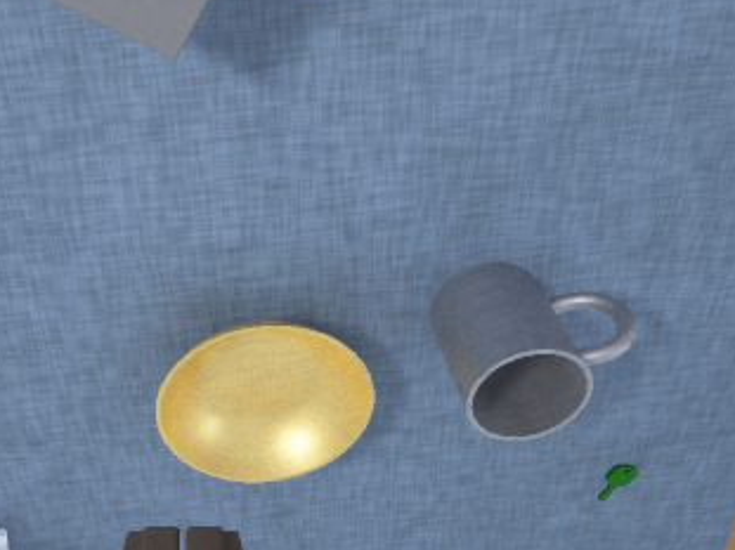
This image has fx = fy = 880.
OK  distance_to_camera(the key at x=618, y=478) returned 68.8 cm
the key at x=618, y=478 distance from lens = 68.8 cm
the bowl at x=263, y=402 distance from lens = 57.2 cm
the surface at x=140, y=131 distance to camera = 44.1 cm
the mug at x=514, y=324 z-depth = 49.9 cm
